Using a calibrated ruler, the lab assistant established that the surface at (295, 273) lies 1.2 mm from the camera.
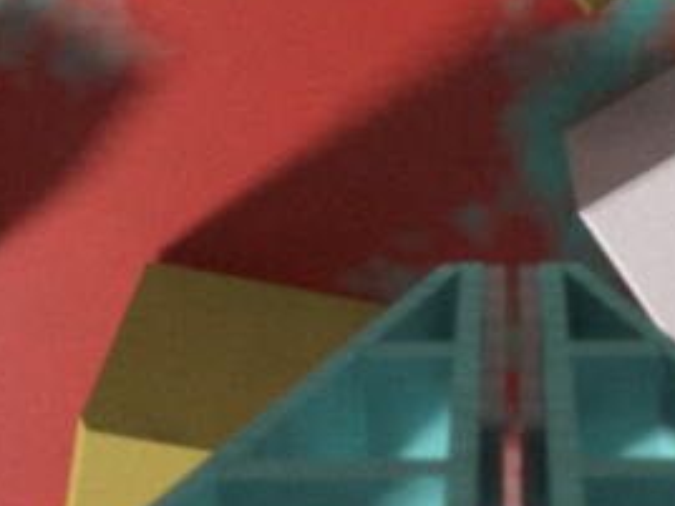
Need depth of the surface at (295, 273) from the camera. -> About 256 mm, going by the photo. Is 1.2 mm a typo?
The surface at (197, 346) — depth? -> roughly 234 mm
